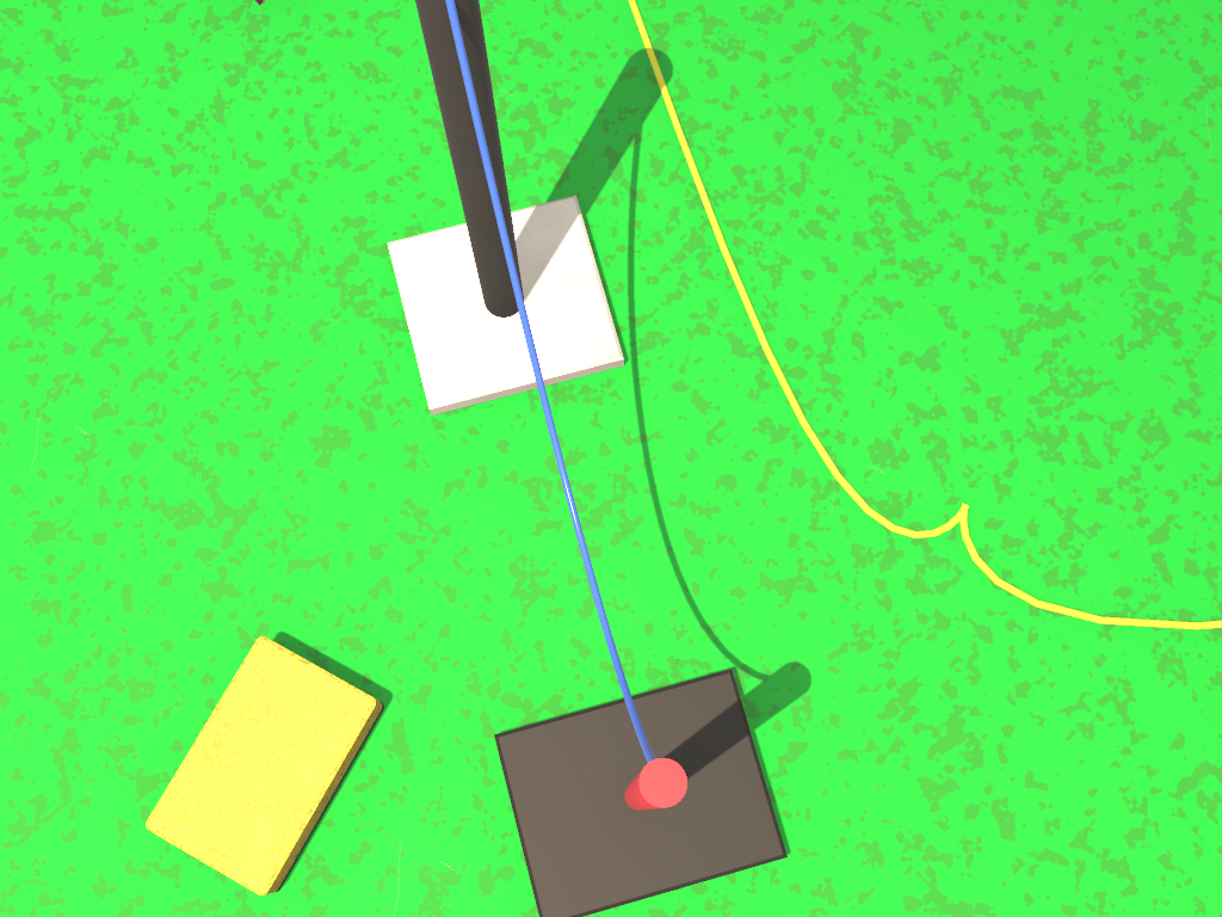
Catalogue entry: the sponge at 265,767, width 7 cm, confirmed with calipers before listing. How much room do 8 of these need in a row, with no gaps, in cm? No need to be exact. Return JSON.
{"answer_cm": 56}
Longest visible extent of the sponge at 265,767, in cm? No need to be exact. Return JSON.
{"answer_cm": 10}
